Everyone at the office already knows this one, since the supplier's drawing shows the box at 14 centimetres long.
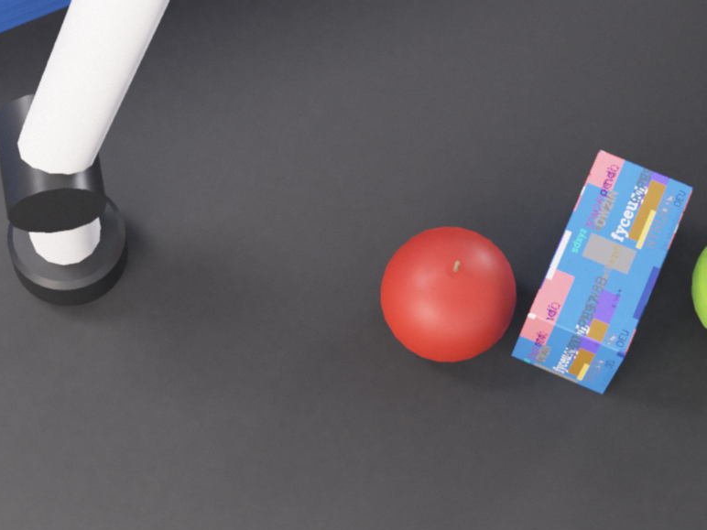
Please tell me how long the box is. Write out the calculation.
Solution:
Real span ~ 14.0 cm (as stated)
Answer: 14.0 cm
